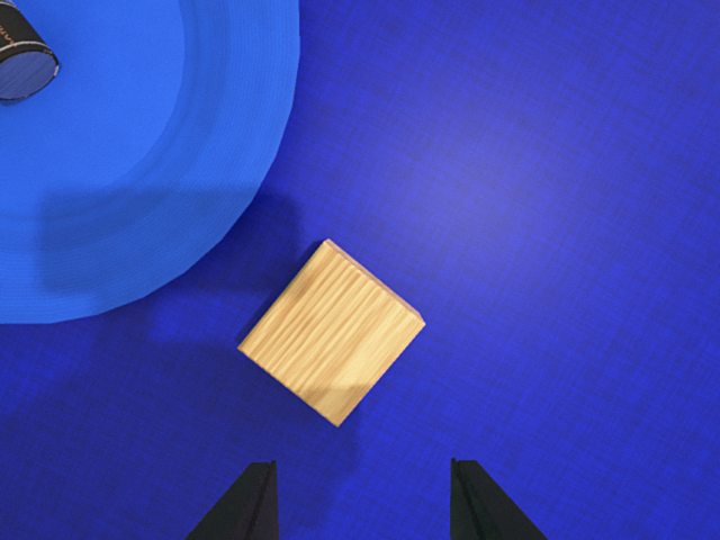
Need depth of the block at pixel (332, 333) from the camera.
I'd say 6.8in.
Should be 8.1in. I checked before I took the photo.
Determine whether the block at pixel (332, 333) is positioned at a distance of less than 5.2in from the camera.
No
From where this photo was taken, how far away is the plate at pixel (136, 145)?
That's 8.7in.
